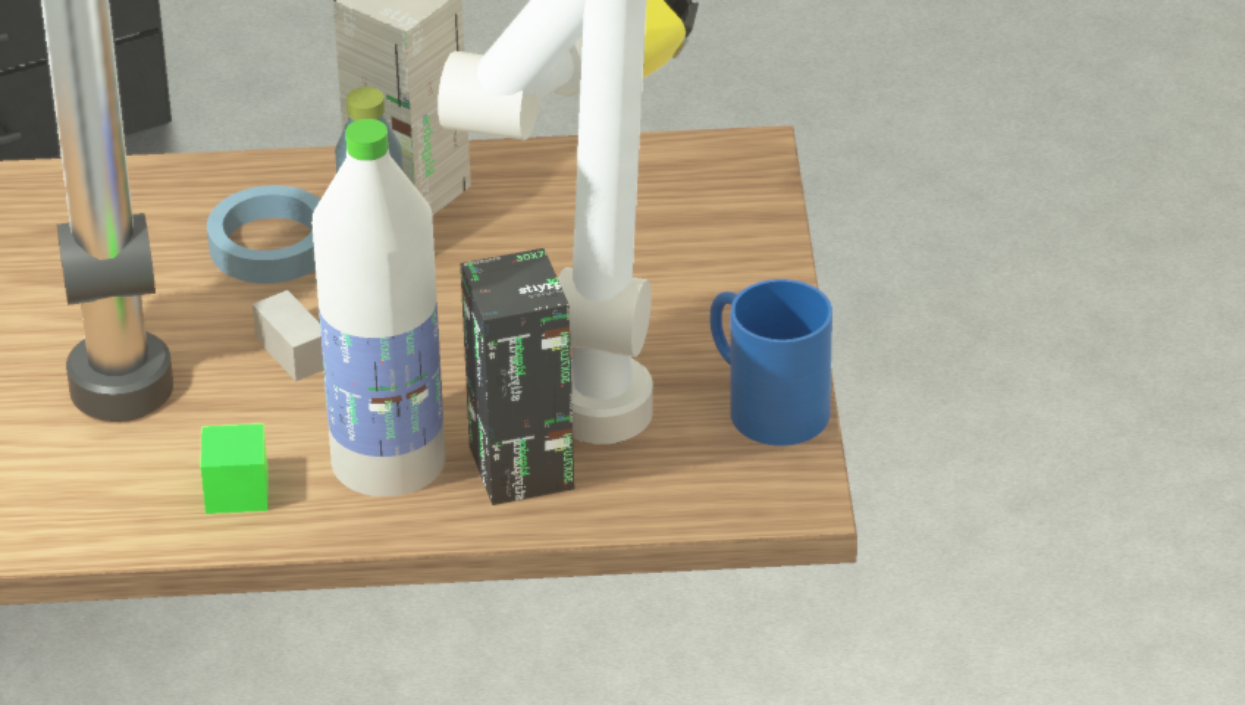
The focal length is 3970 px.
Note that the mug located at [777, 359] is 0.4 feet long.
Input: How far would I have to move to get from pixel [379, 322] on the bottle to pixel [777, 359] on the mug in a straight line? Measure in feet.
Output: 1 foot
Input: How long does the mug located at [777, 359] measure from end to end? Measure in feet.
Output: 0.4 feet
